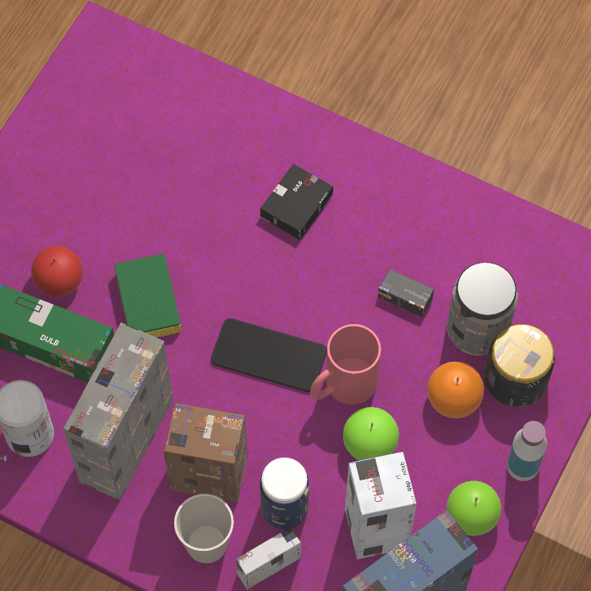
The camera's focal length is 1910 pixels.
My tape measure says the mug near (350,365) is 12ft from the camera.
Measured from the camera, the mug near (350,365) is 12ft away.
